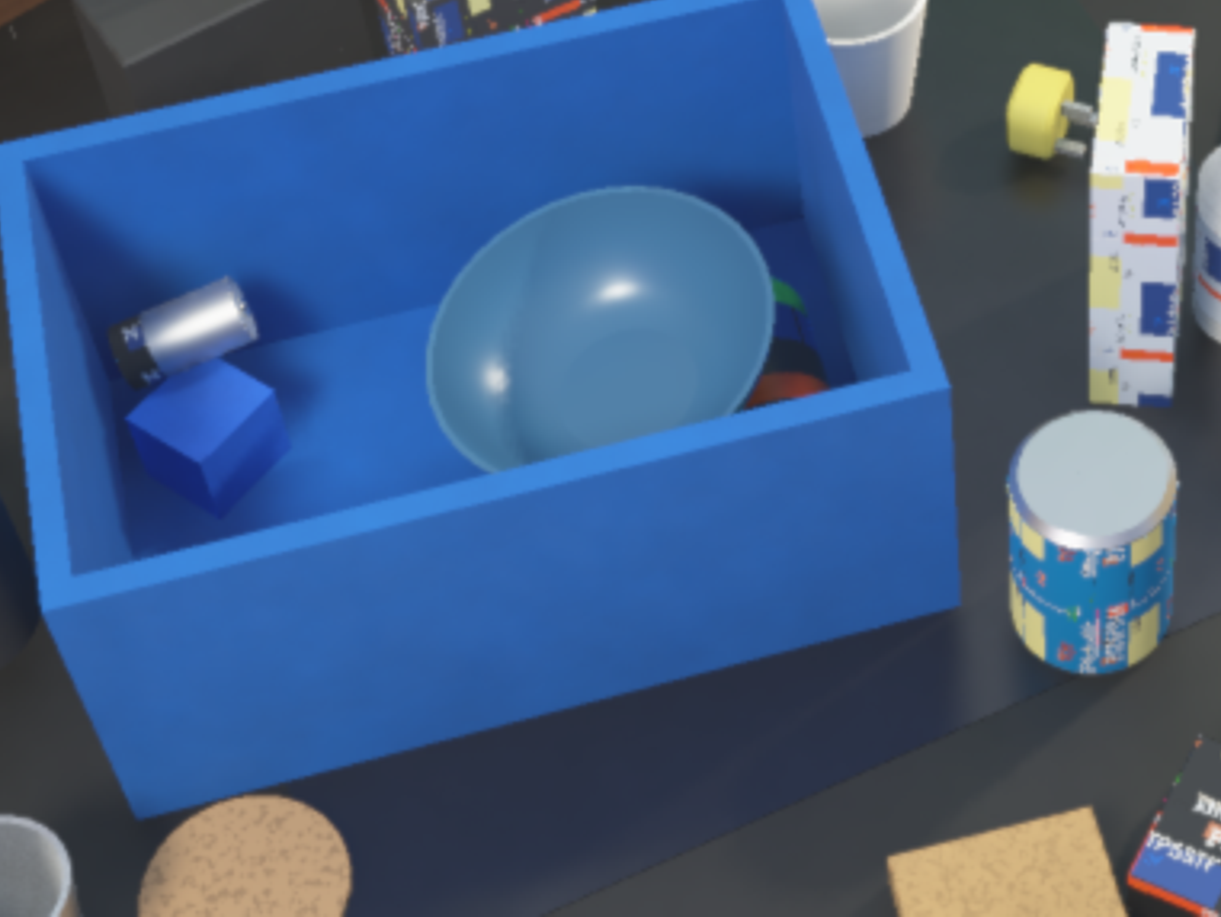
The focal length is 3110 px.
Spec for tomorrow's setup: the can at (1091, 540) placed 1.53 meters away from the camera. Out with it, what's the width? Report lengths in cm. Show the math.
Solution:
Distance ≈ 136.4 cm
Opposite edges: (1011, 541), (1174, 541)
Size in the image = 1174 − 1011 = 163 px
True size = distance × size in the image / focal length = 136.4 × 163 / 3110 = 7.1 cm
